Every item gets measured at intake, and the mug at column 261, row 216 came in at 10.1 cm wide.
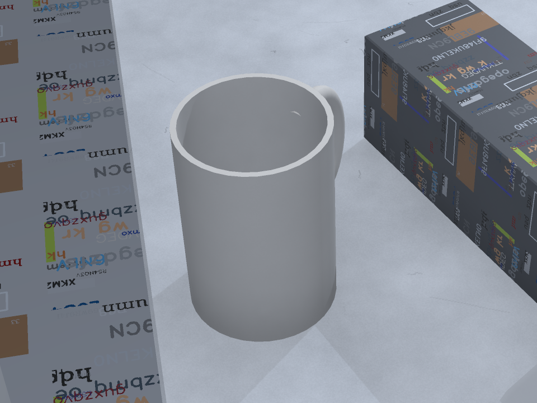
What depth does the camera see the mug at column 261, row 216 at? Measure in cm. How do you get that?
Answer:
Real size ≈ 10.1 cm (your figure)
Endpoints: (179, 207), (334, 207)
Apparent size = 334 - 179 = 155 px
Focal length ≈ 1250 px
Depth = focal length × real size / apparent size = 1250 × 10.1 / 155 = 81.5 cm
